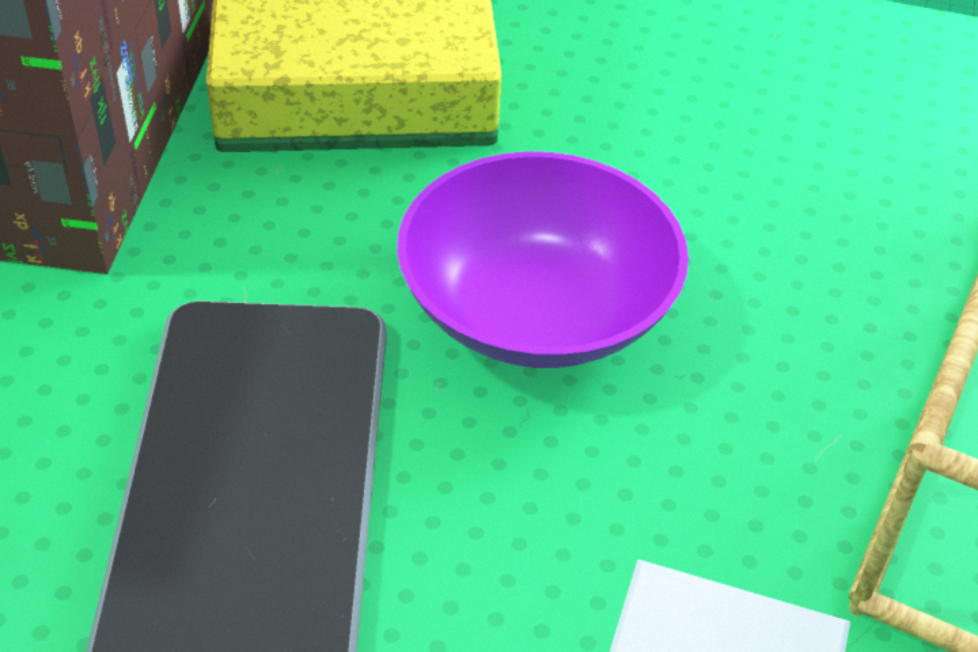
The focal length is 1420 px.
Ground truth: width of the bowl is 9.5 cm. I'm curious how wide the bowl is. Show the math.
Actual size ≈ 9.5 cm, as given
Answer: 9.5 cm
